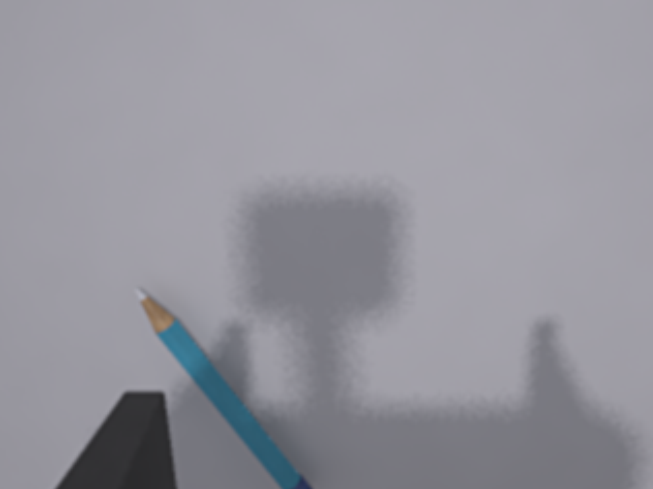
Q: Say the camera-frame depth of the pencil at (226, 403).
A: 22.3 centimeters
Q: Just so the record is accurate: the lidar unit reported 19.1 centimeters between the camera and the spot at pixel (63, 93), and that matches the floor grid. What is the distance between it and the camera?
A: 19.1 centimeters
